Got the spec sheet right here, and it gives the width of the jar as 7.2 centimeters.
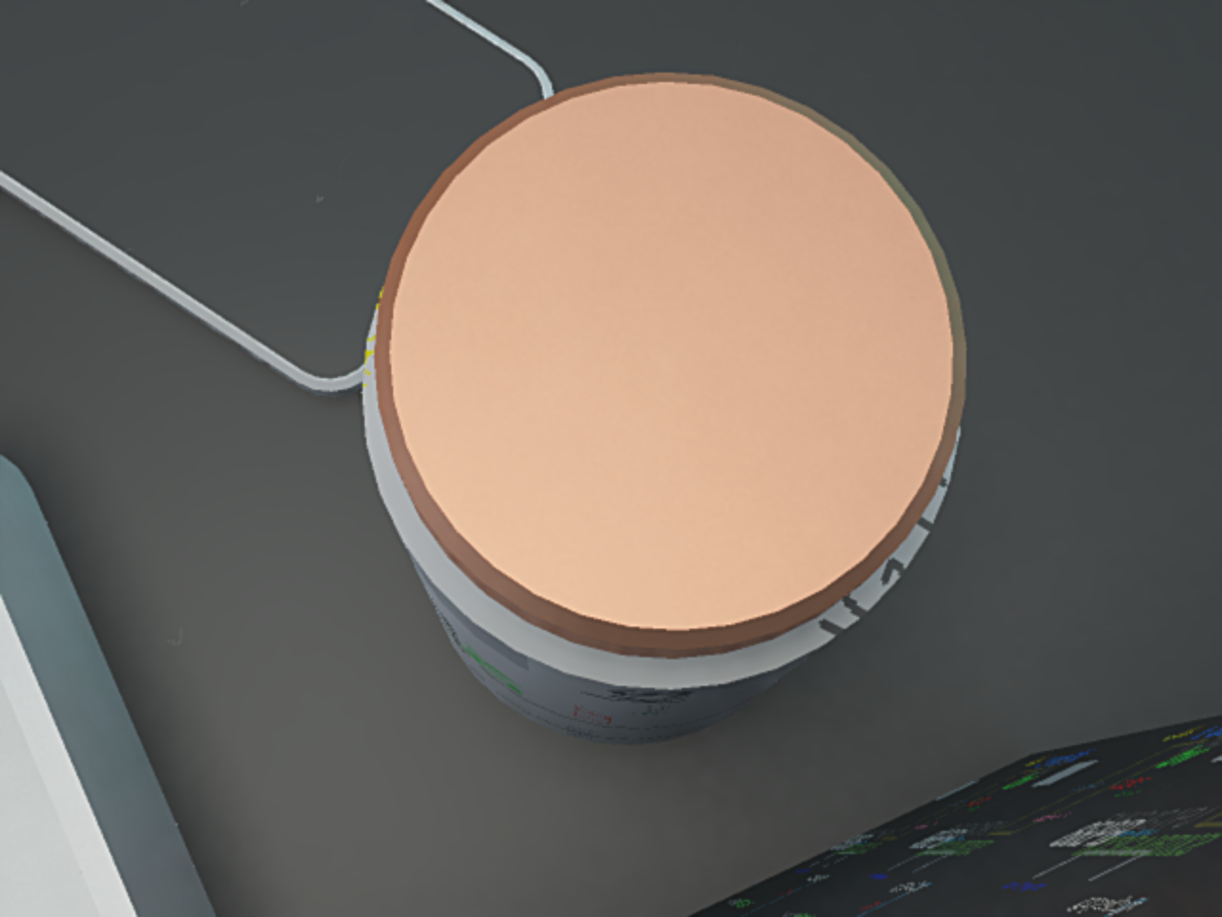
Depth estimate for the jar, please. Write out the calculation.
Physical size = 7.2 cm (given)
Endpoints: (398, 526), (941, 254)
Size in the image = √((941 - 398)² + (526 - 254)²) = 607 px
Focal length ≈ 2010 px
Depth = focal length × physical size / size in the image = 2010 × 7.2 / 607 = 23.8 cm
